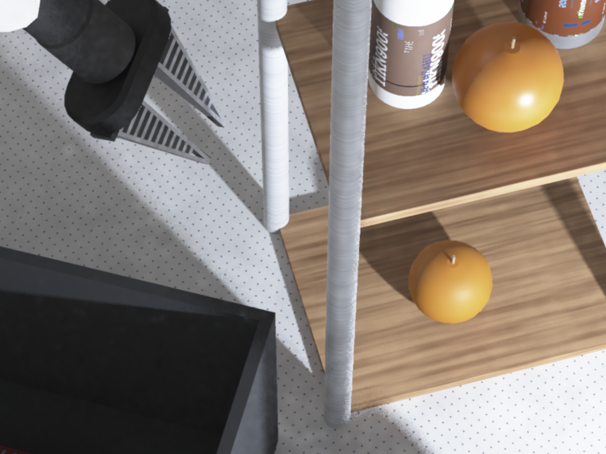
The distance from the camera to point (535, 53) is 1.32m.
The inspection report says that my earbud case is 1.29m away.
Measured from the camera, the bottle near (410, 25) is 1.29m away.
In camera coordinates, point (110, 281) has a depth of 1.41m.
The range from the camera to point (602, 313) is 1.63m.
